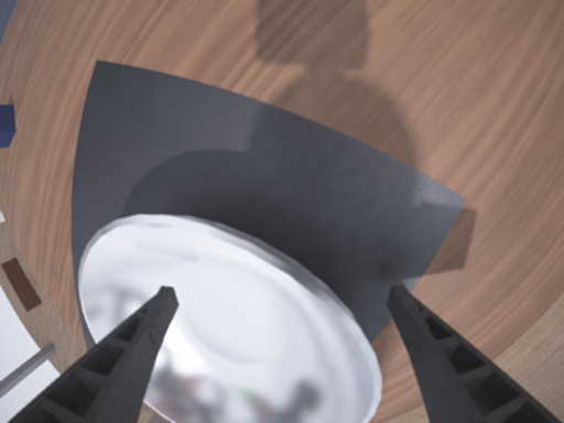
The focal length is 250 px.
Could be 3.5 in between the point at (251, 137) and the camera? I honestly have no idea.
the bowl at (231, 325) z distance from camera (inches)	5.6
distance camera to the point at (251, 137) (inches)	4.6
